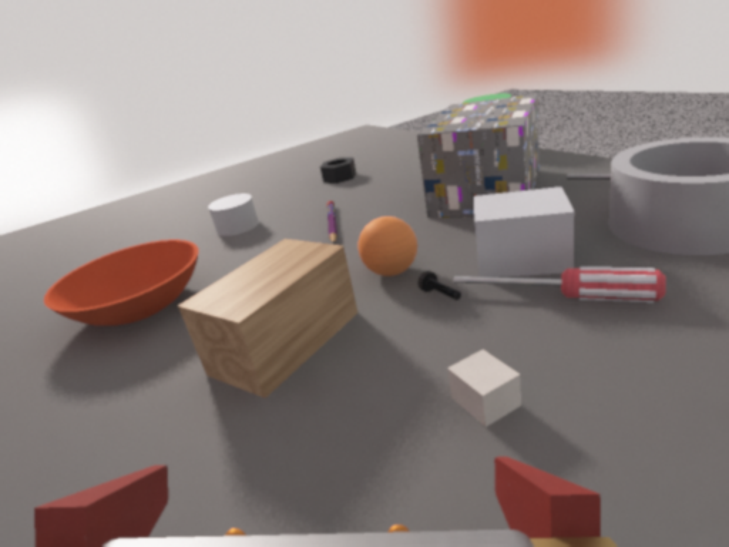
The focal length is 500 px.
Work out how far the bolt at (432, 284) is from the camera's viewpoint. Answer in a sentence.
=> The depth is 32.5 centimeters.
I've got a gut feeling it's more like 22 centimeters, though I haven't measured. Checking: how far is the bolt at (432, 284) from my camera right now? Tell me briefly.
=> Roughly 32.5 centimeters from the viewpoint.
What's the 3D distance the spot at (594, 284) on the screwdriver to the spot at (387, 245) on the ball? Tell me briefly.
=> roughly 13 centimeters
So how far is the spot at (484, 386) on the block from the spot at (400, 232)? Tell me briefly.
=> Approximately 14.8 centimeters.
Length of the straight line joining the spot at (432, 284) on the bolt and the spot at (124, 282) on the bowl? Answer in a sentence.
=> They're about 26.4 centimeters apart.
